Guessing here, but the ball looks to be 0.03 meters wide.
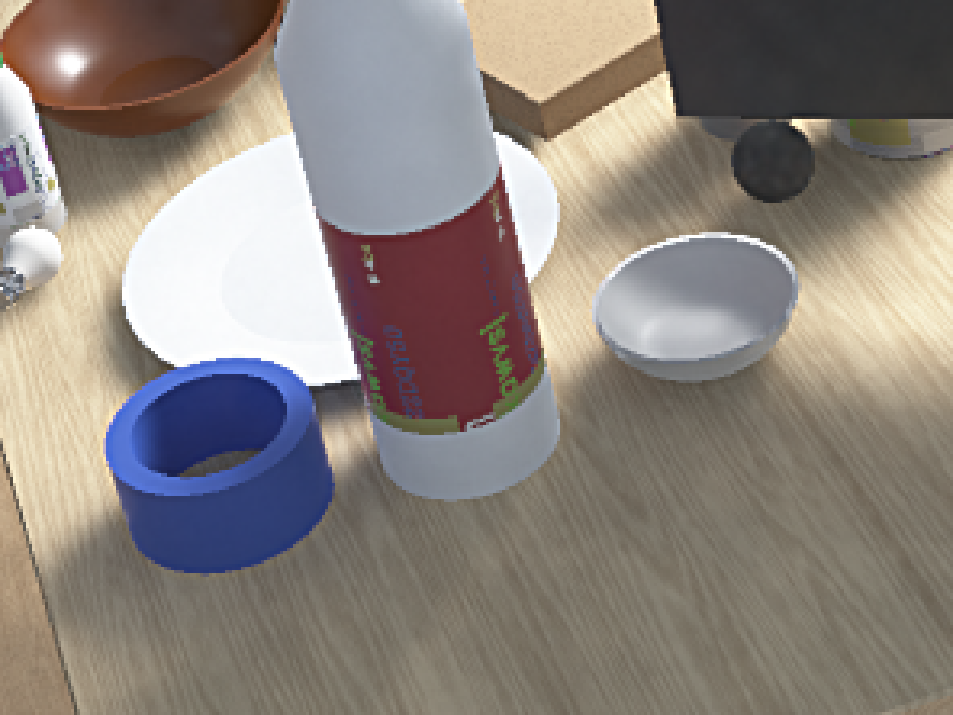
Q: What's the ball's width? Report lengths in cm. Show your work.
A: Distance from the camera ≈ 164.8 cm
Edge pixels: (732, 161), (812, 161)
Span in pixels = 812 - 732 = 80 px
Focal length ≈ 3240 px
Real span = distance from the camera · span in pixels / focal length = 164.8 · 80 / 3240 = 4.1 cm
